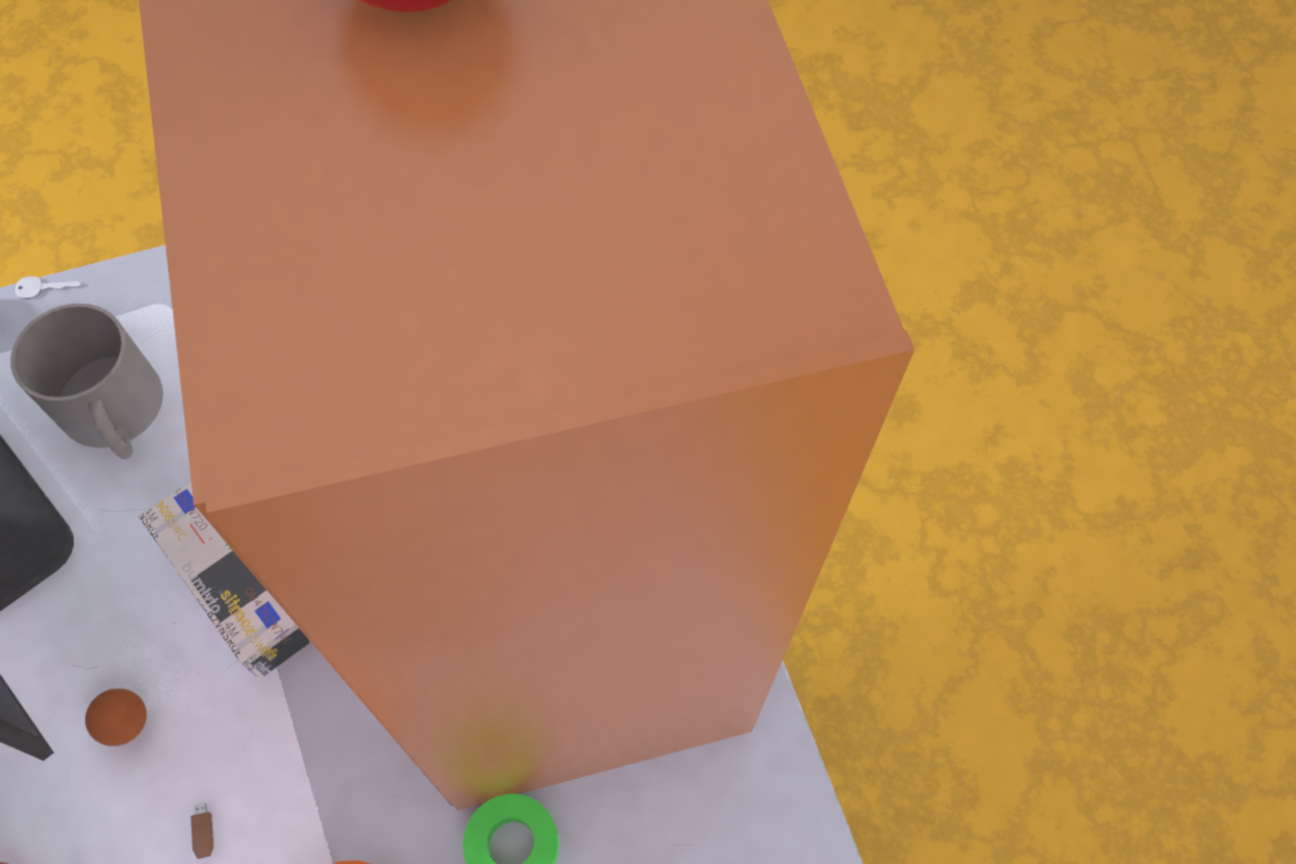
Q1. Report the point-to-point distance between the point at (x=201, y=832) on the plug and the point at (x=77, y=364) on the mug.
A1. About 39.6 centimeters, straight-line.

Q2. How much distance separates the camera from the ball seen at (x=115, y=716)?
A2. 82.8 centimeters from the camera.

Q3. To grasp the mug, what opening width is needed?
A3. roughly 11.5 centimeters

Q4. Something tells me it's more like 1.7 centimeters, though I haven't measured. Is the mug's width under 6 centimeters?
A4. No

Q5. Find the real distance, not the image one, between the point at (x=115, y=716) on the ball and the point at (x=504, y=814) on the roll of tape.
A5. I get 27.6 centimeters.

